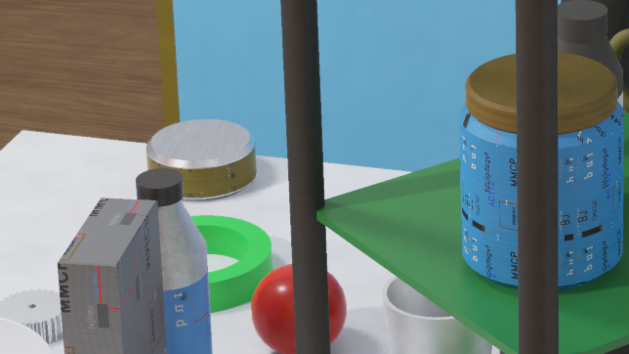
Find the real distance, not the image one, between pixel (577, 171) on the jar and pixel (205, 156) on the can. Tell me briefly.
Around 70 cm.
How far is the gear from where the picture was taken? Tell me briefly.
Its depth is about 178 cm.
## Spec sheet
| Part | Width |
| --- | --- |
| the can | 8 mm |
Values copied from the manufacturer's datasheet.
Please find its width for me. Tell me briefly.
About 8 cm, going by the photo. Is 8 mm a typo?
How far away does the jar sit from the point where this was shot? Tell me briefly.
I'd estimate 134 cm.
